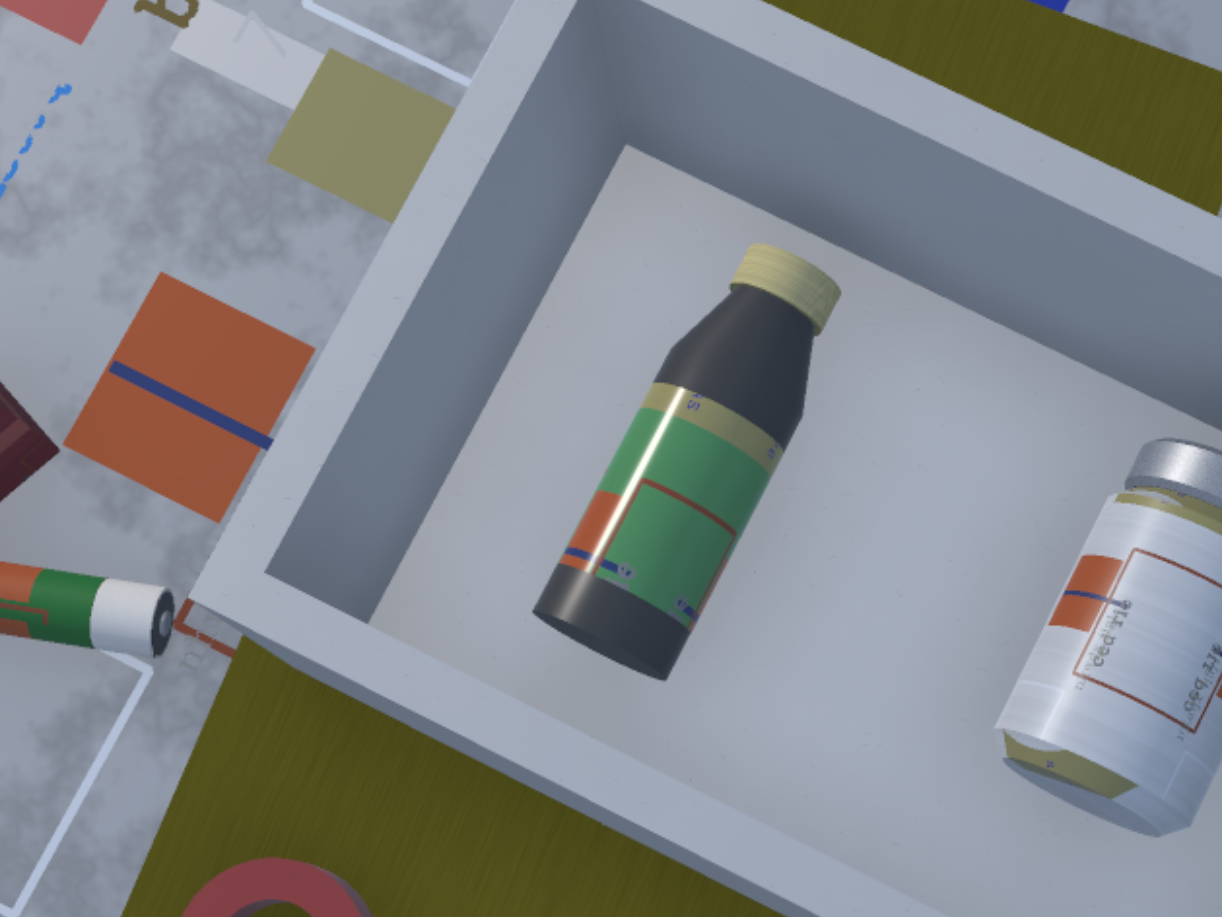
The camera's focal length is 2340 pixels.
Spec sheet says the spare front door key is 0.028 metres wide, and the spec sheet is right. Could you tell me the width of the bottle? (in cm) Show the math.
Depth: about 66.1 cm
Edge pixels: (631, 420), (764, 489)
Span in pixels = sqrt((764 - 631)^2 + (489 - 420)^2) = 150 px
Physical span = depth * span in pixels / focal length = 66.1 * 150 / 2340 = 4.2 cm
